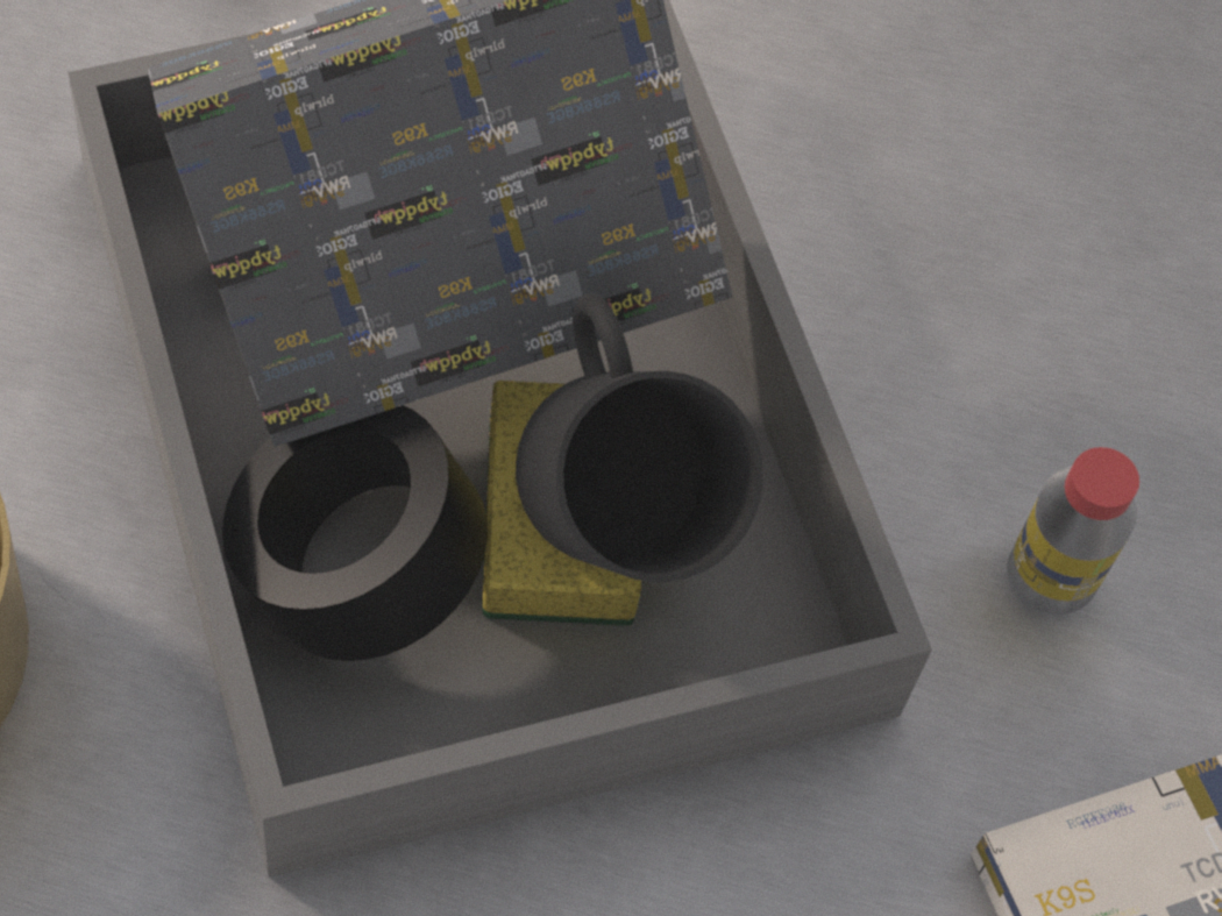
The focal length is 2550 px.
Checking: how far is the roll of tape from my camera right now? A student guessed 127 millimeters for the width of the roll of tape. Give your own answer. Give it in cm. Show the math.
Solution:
Actual size ≈ 10.8 cm
Endpoints: (256, 600), (456, 461)
Size in pixels = √((456 − 256)² + (600 − 461)²) = 244 px
Distance from the camera = focal length × actual size / size in pixels = 2550 × 10.8 / 244 = 112.9 cm
